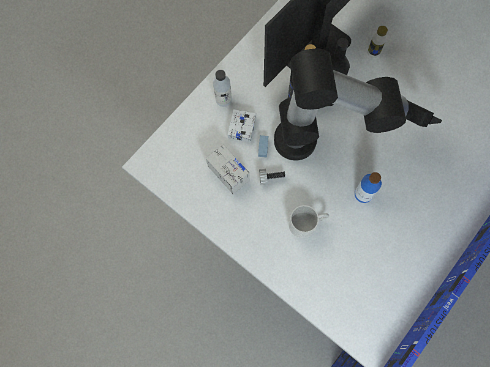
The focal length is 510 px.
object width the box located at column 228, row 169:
0.08 m.
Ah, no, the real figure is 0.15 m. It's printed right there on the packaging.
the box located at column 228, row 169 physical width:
0.15 m.
